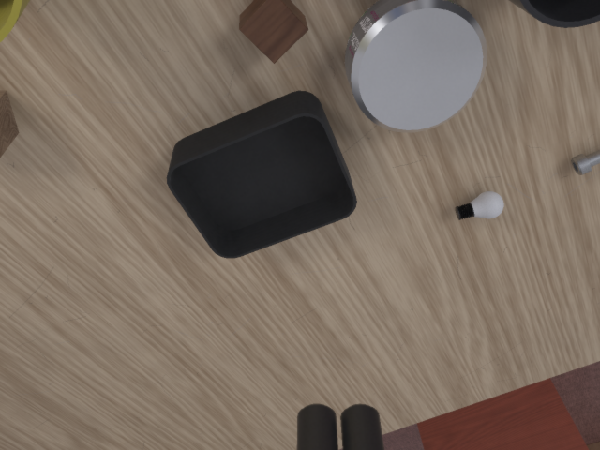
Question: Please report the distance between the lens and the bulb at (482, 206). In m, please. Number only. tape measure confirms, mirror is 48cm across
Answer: 0.407

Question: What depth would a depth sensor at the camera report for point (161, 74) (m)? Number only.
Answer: 0.341

